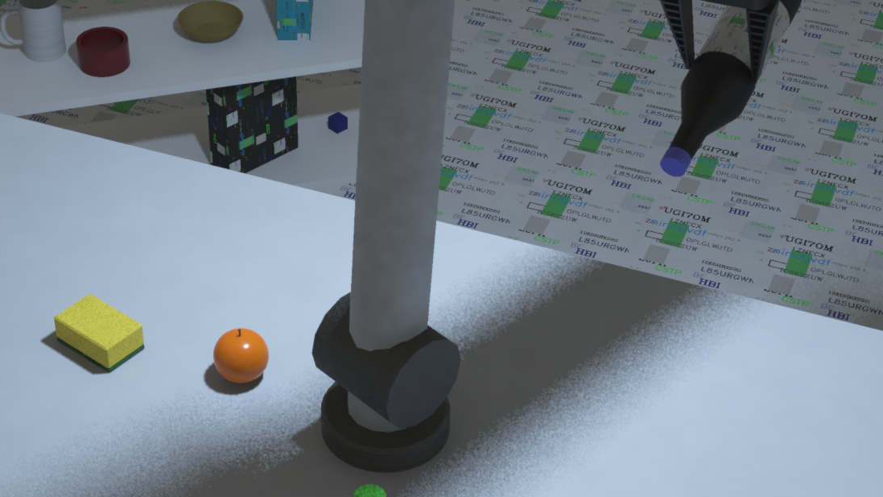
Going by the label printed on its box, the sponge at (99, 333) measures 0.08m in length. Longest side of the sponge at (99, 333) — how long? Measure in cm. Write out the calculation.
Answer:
True size ≈ 8.0 cm (as stated)
There's nothing to calculate: the length is 8.0 cm.
